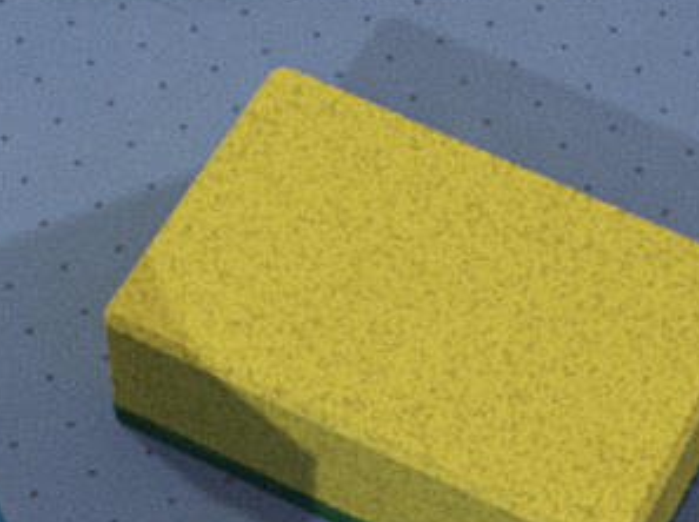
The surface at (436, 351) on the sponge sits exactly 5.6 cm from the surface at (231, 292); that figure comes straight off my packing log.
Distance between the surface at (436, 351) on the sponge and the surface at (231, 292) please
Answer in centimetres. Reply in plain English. I get 5.6 cm.
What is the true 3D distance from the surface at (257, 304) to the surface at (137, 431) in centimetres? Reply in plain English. 6.1 cm
